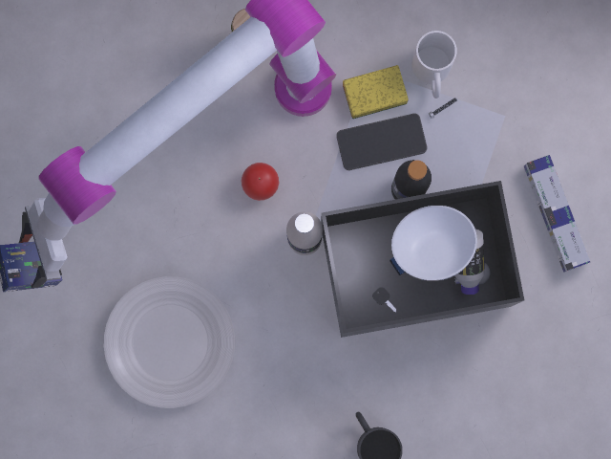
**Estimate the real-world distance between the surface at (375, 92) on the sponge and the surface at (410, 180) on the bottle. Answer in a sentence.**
It's about 0.8ft.

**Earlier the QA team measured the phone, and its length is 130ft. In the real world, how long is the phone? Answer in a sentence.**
Roughly 0.5ft. The 130ft figure must have the wrong number or unit.

